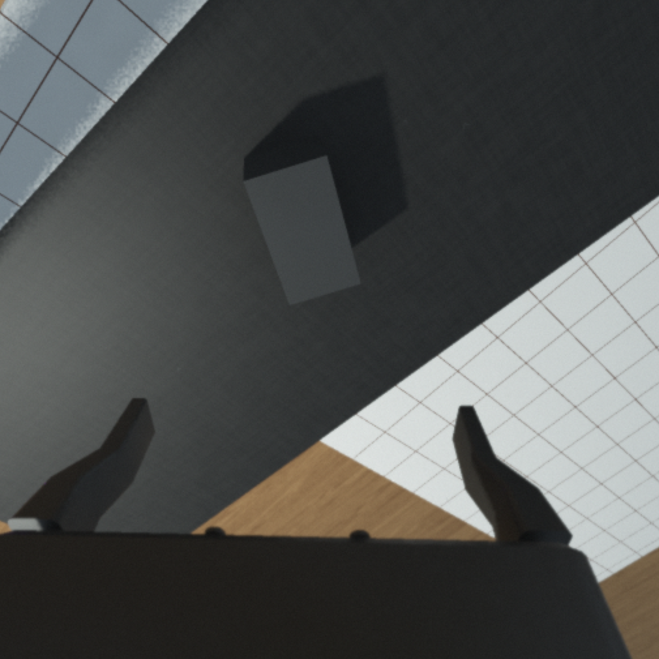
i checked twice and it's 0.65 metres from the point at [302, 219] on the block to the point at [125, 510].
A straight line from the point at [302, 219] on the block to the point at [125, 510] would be 0.65 metres long.
